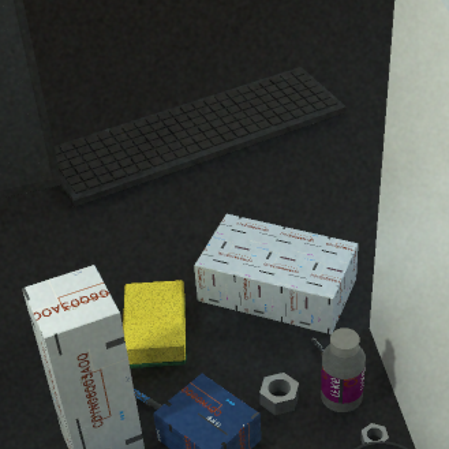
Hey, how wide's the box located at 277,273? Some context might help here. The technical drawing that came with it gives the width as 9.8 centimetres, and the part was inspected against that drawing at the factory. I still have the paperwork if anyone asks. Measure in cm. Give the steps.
Actual span ≈ 9.8 cm (from the question)
Answer: 9.8 cm
